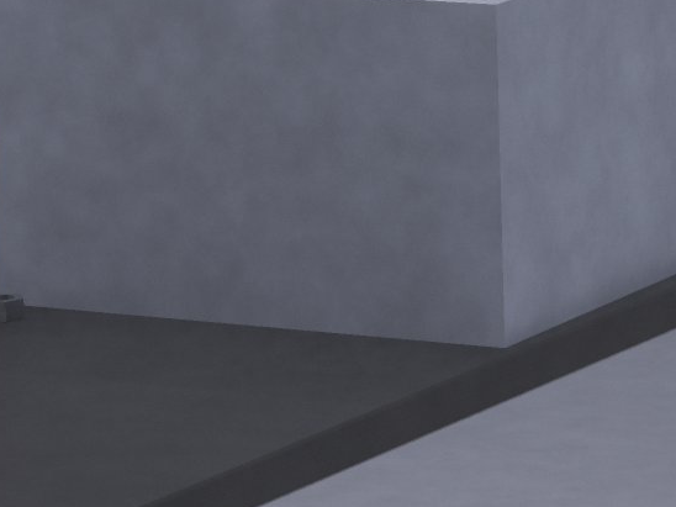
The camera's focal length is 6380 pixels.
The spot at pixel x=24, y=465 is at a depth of 376 cm.
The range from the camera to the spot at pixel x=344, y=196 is 407 cm.
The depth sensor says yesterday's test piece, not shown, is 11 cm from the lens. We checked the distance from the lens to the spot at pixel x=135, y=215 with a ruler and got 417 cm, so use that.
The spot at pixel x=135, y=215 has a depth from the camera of 417 cm.
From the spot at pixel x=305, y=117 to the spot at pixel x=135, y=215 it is 15 cm.
